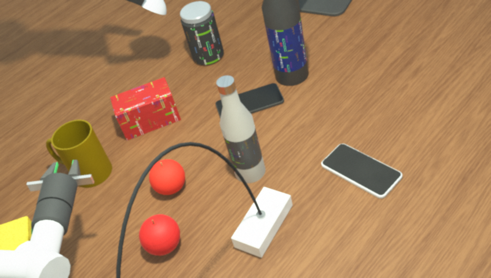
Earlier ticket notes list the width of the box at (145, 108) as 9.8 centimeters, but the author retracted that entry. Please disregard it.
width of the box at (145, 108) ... 12.4 centimeters
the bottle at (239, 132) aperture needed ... 5.8 centimeters
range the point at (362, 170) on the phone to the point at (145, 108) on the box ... 46.8 centimeters
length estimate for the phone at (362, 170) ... 13.9 centimeters
